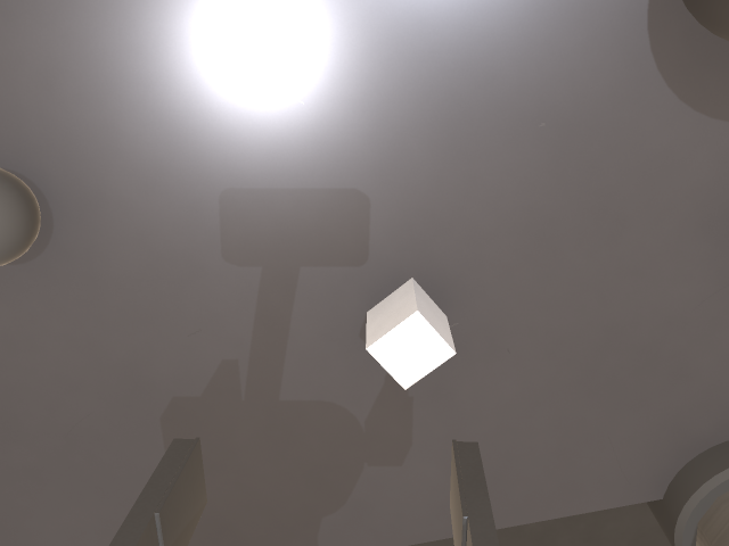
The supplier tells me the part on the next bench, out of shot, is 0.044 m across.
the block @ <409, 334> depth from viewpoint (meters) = 0.255
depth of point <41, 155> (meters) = 0.268
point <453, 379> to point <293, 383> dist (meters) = 0.081
